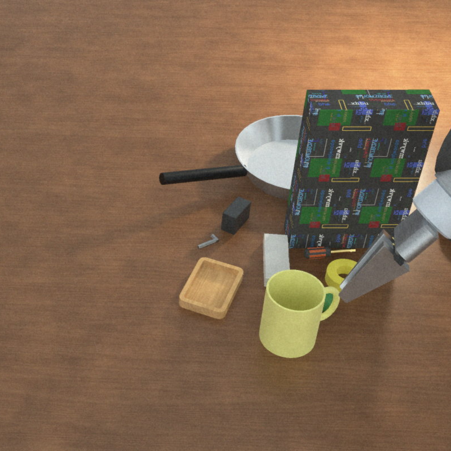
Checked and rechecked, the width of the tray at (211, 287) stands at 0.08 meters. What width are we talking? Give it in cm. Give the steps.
Physical size ≈ 8.0 cm (as stated)
There's nothing to calculate: the width is 8.0 cm.
